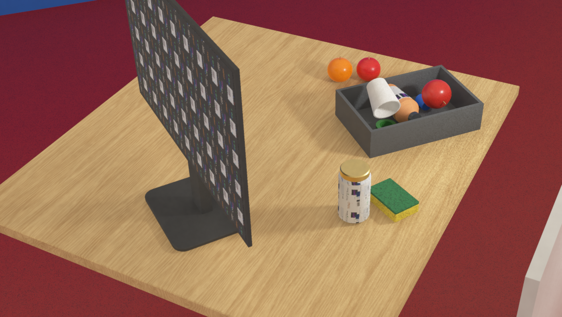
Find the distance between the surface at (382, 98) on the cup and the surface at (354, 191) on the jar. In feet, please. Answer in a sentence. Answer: As the crow flies, the surface at (382, 98) on the cup to the surface at (354, 191) on the jar is 1.1 ft.
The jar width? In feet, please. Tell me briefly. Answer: The jar measures 0.2 ft across.
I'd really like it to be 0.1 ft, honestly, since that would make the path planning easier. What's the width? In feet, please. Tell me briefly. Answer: Measured across, the jar comes to 0.2 ft.
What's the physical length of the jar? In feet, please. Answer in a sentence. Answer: The true length of the jar, not its pixel size, is 0.5 ft.
